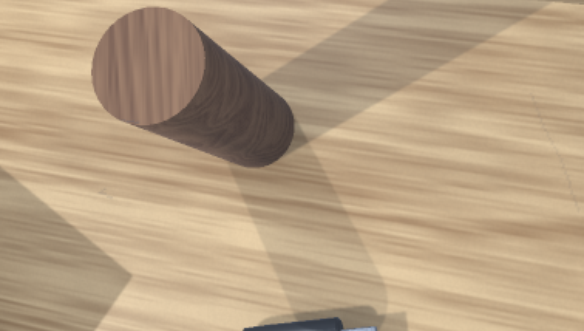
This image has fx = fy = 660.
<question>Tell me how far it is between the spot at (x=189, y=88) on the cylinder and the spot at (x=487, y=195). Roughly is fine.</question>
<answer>8 cm</answer>
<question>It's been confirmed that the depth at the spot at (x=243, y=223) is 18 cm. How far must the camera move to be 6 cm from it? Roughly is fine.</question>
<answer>12 cm</answer>
